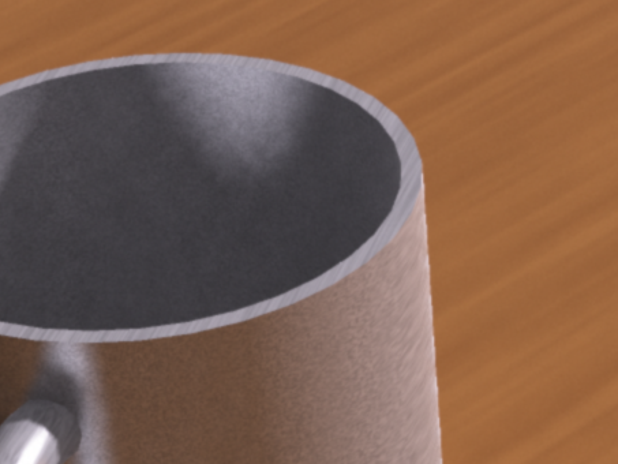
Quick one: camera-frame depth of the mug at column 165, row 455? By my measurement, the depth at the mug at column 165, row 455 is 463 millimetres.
463 millimetres from the camera.
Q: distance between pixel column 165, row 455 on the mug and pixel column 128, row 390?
I get 12 millimetres.
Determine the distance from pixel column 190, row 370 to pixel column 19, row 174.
I get 78 millimetres.
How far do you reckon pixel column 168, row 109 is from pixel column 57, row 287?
Straight line: 35 millimetres.
